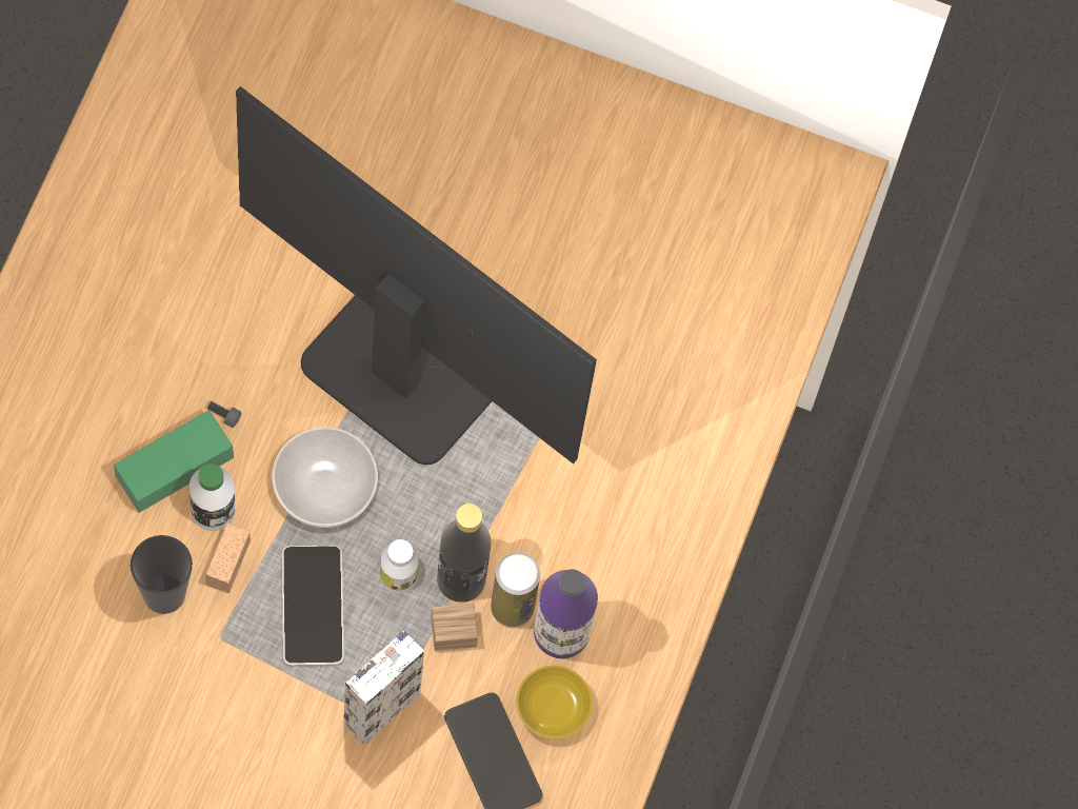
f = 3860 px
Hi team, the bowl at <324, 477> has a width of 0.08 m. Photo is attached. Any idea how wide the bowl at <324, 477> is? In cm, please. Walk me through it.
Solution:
True size ≈ 8.0 cm, as given
No estimate is needed, so the answer is 8.0 cm.
